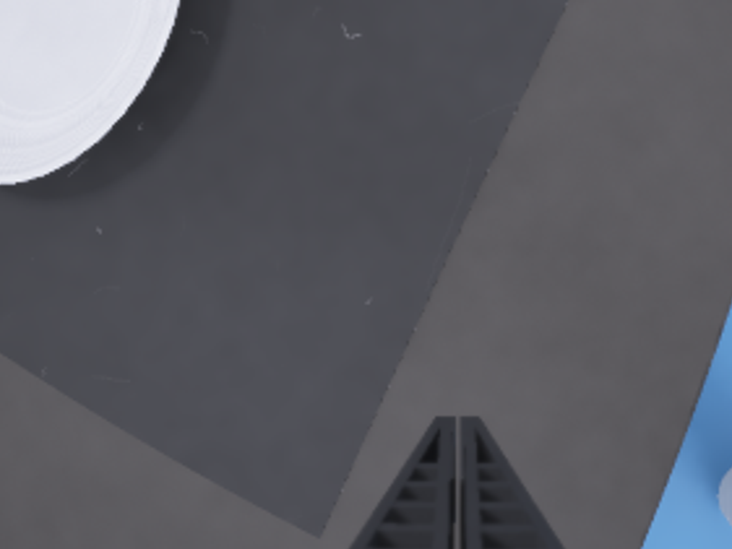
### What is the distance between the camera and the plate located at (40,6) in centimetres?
29.6

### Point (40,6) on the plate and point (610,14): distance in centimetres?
22.3

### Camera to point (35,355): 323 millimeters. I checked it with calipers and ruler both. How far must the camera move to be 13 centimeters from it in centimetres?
19.3

